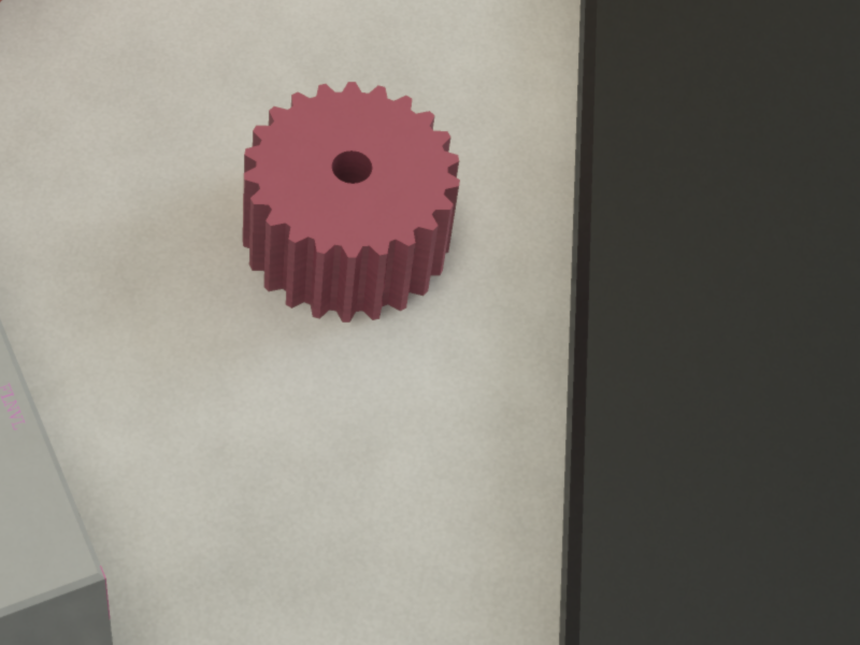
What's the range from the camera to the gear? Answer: 36.7cm
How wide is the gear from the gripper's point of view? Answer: 3.7cm
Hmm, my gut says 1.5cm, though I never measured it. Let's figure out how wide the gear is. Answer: 3.7cm
